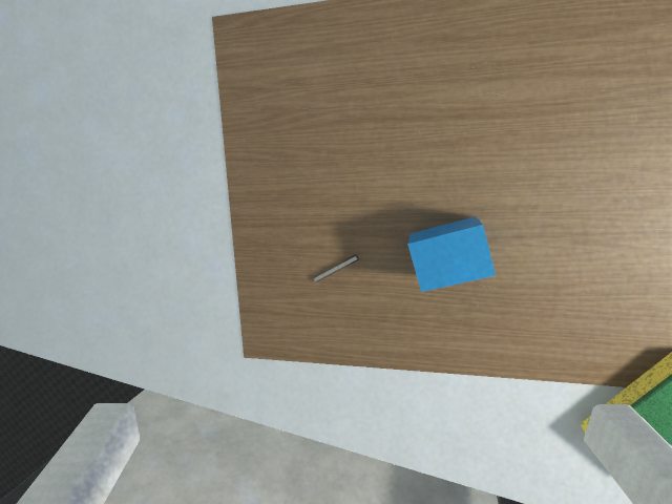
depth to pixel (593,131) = 31 centimeters
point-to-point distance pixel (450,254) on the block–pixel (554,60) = 17 centimeters
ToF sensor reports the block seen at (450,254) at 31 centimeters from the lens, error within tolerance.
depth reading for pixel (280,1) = 35 centimeters
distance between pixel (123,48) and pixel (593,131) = 44 centimeters
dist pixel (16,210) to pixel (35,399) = 181 centimeters
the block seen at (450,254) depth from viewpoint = 31 centimeters
